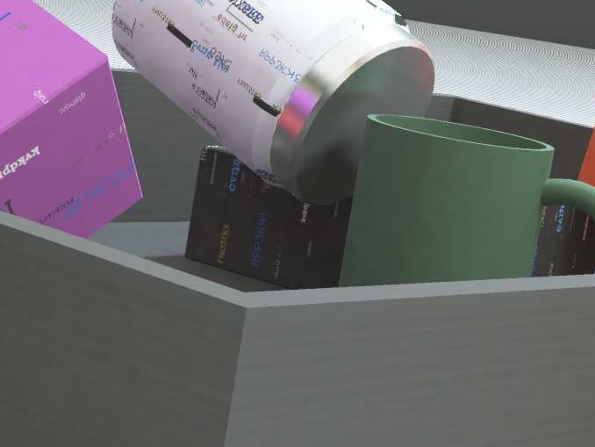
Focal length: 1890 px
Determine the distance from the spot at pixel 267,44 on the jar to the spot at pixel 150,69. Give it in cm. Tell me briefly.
roughly 6.7cm

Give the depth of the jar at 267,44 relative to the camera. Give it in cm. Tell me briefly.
About 73cm from the camera.

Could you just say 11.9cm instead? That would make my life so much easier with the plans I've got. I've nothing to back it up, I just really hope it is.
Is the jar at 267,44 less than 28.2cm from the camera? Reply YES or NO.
NO

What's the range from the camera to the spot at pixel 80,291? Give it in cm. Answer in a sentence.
The camera is 42cm from the spot at pixel 80,291.

